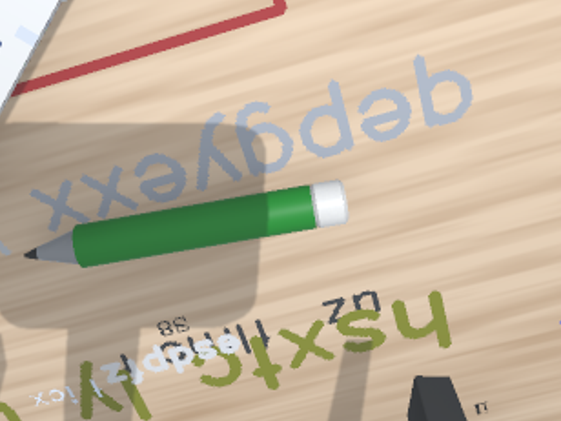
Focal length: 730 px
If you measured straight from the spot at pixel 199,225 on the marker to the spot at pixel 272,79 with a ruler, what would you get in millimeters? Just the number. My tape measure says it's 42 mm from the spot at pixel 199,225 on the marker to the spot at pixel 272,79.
42
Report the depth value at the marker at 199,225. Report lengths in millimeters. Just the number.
189
